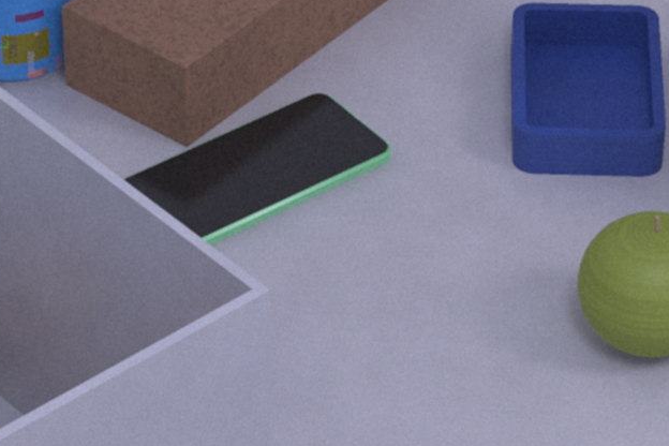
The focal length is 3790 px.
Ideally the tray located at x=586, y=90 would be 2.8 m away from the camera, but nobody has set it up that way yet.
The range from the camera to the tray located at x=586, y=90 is 2.33 m.
